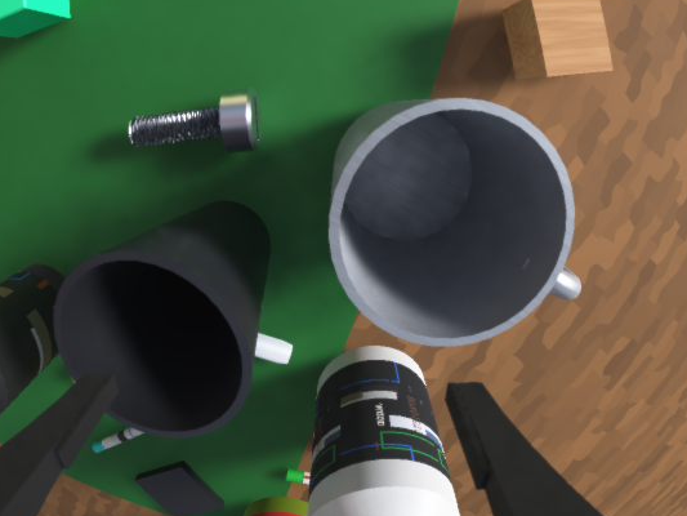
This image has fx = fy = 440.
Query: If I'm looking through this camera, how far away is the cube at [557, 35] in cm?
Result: About 16.2 centimetres
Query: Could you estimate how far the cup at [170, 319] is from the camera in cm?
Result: About 19 centimetres
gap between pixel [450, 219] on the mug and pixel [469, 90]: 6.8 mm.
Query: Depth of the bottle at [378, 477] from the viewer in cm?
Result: About 15.7 centimetres
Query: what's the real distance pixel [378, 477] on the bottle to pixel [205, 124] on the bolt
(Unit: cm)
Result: About 17 centimetres
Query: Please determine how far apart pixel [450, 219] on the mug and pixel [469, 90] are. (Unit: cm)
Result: Roughly 6.8 centimetres. The 6.8 mm figure must have the wrong number or unit.
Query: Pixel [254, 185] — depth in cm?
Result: About 22.1 centimetres
